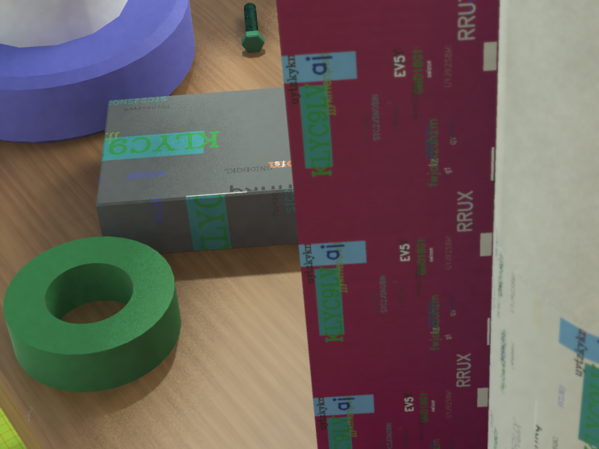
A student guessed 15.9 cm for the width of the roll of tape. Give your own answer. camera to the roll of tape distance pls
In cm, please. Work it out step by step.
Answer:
Real size ≈ 6.0 cm
Edges: (10, 334), (176, 294)
Apparent size = √((176 - 10)² + (334 - 294)²) = 171 px
Focal length ≈ 1410 px
Depth = focal length · real size / apparent size = 1410 · 6.0 / 171 = 49.5 cm
